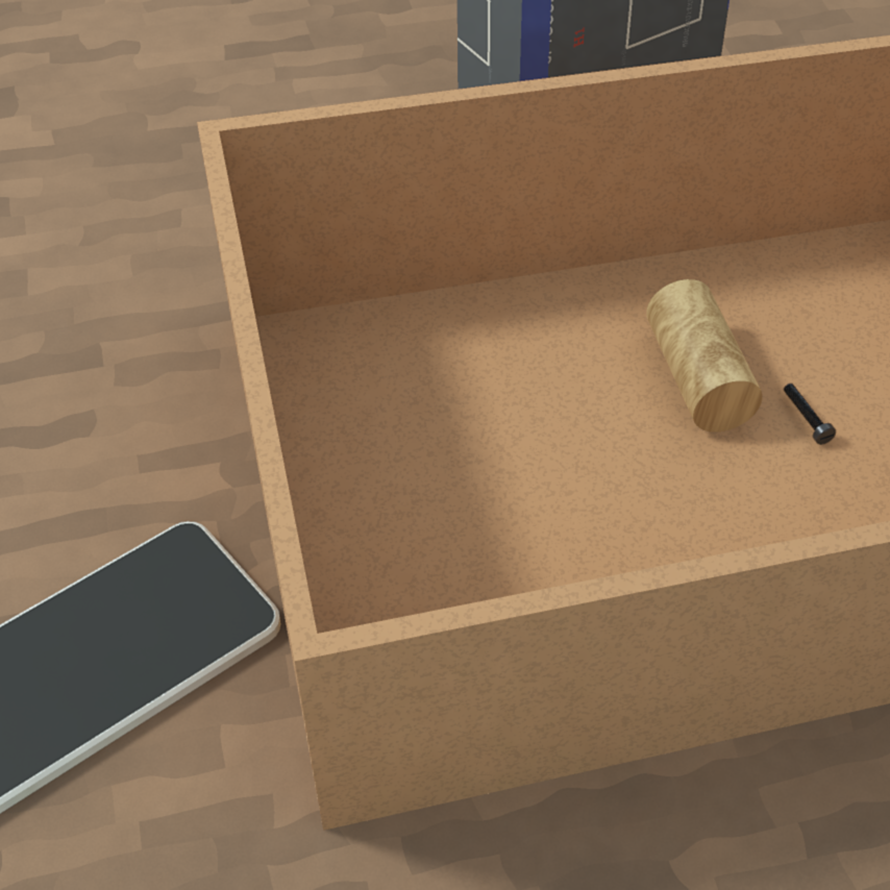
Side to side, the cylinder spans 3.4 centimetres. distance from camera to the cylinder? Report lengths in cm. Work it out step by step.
Physical span = 3.4 cm (given)
Endpoints: (671, 371), (734, 339)
Apparent span = sqrt((734 - 671)**2 + (371 - 339)**2) = 71 px
Focal length ~ 1430 px
Depth = focal length * physical span / apparent span = 1430 * 3.4 / 71 = 68.5 cm
